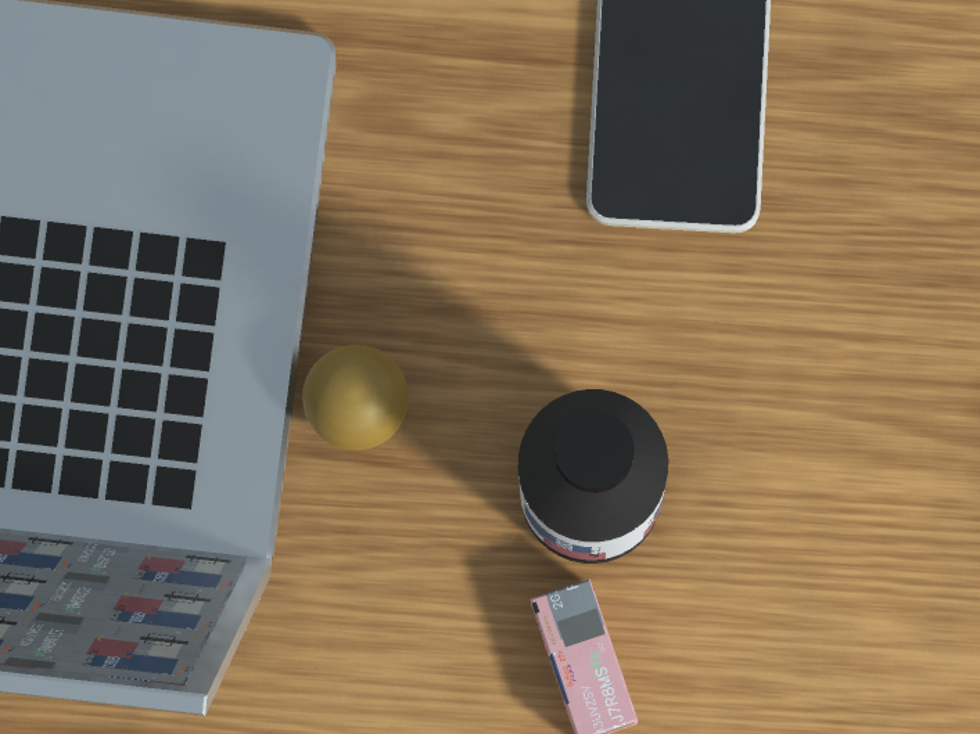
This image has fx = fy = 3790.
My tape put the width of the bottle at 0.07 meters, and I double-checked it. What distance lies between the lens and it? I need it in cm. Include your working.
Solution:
Actual size ≈ 7.0 cm (as stated)
Endpoints: (519, 476), (667, 476)
Size in the image = 667 − 519 = 148 px
Depth = focal length × actual size / size in the image = 3790 × 7.0 / 148 = 179.3 cm
